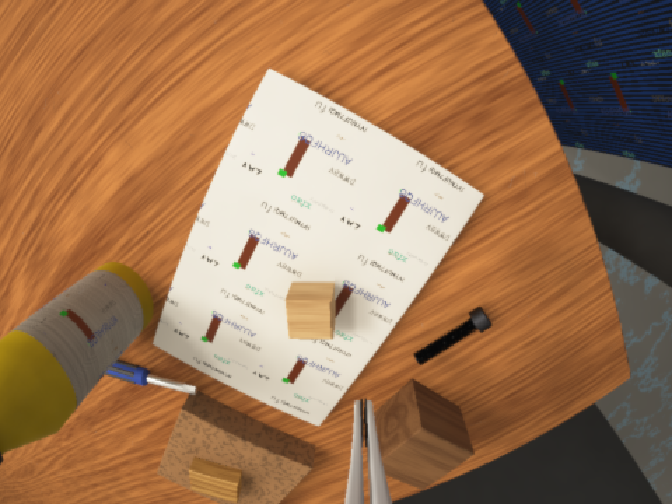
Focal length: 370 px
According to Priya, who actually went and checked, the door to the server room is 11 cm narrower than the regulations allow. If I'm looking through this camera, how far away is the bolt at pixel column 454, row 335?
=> About 22 cm.
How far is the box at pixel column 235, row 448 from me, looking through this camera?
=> About 24.7 cm.
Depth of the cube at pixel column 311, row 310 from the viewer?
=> About 19.2 cm.
